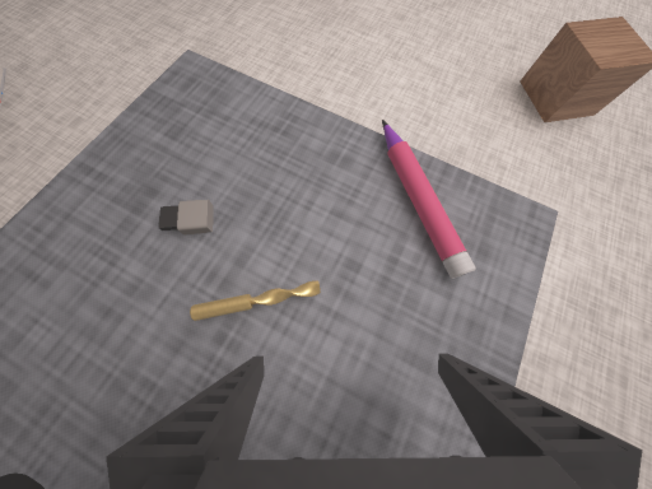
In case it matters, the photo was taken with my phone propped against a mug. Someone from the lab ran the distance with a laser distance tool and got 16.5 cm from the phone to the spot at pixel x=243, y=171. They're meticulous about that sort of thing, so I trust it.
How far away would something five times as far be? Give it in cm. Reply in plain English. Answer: That comes to 82.5 cm.
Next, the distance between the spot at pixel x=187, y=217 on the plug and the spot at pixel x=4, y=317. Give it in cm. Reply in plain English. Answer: Straight line: 9.8 cm.
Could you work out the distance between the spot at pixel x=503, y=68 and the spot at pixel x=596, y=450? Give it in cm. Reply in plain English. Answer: Straight line: 24.5 cm.
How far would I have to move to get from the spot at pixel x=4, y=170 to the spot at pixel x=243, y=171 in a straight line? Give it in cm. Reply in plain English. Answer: Straight line: 14 cm.
